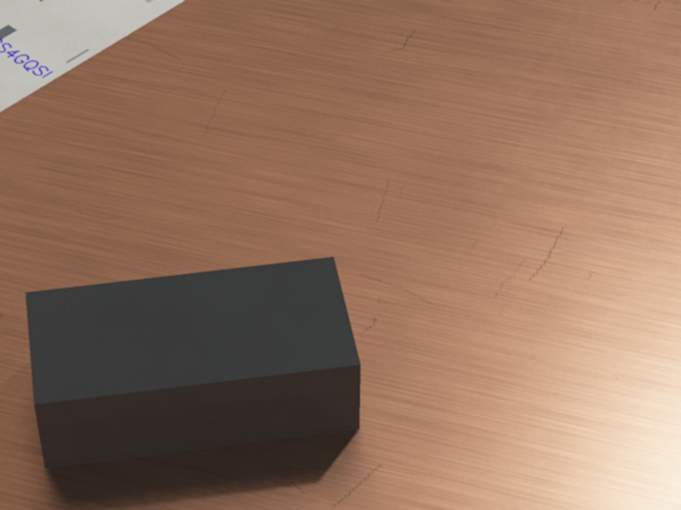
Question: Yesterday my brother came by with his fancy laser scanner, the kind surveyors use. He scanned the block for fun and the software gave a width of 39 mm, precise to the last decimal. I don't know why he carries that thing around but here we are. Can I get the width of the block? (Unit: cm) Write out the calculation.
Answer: Real size = 3.9 cm (from the question)
So the width is 3.9 cm.
